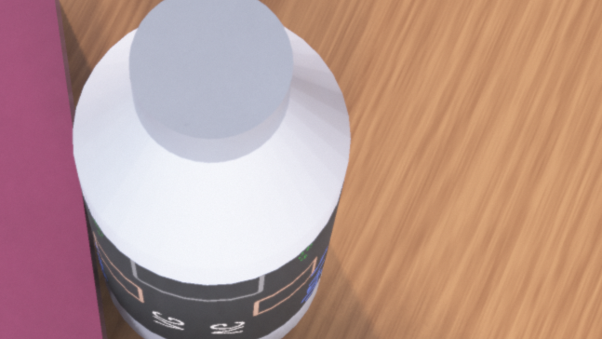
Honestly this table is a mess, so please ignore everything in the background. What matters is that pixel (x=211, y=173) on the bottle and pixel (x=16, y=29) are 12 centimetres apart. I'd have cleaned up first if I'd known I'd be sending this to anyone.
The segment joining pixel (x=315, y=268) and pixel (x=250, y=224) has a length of 6.4 centimetres.
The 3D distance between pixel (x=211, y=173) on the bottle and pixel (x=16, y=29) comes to 12 centimetres.
